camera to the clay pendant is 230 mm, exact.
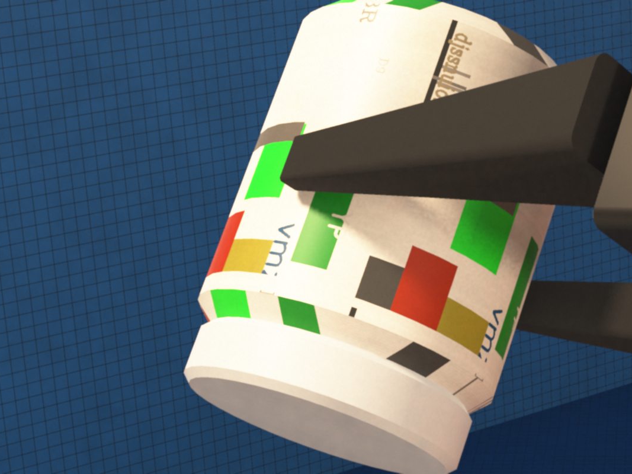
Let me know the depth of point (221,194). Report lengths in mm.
2715 mm
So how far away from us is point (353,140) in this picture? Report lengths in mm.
368 mm
